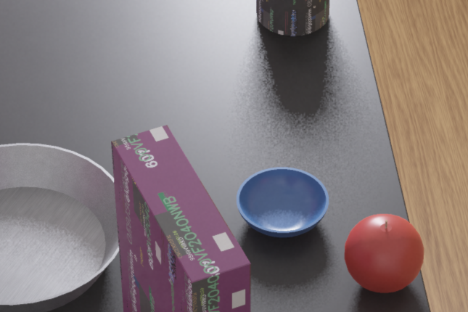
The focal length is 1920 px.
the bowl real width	0.1 m.
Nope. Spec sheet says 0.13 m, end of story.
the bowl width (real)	0.13 m.
